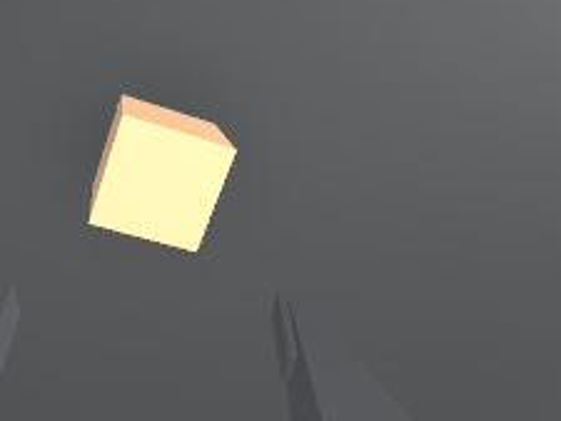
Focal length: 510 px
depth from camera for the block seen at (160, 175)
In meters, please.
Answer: Its depth is about 0.168 m.
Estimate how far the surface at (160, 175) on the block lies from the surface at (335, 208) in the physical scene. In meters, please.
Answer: approx 0.099 m
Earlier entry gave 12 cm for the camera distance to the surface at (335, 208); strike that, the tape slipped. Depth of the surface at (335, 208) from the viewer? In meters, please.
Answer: Its depth is about 0.241 m.
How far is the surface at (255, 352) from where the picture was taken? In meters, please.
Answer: 0.261 m or so.
